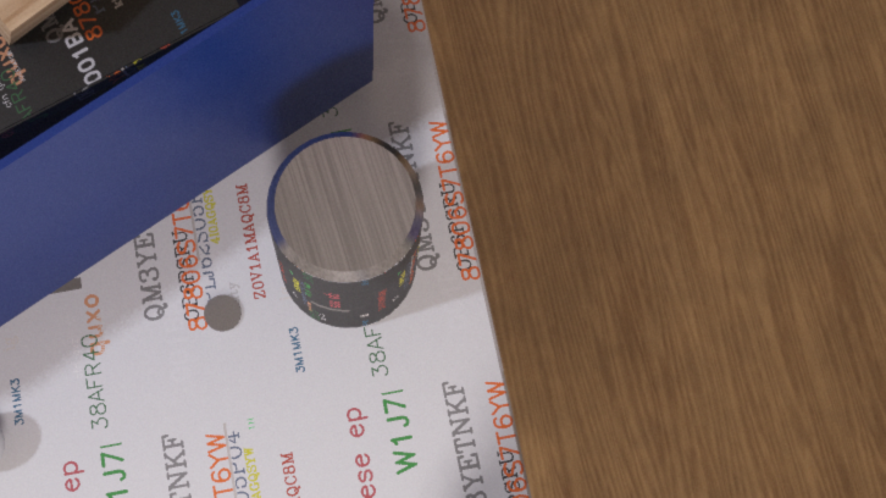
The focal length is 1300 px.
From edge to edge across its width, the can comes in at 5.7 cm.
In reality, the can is 5.7 cm wide.
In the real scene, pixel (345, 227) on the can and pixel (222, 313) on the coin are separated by 10.3 cm, point to point.
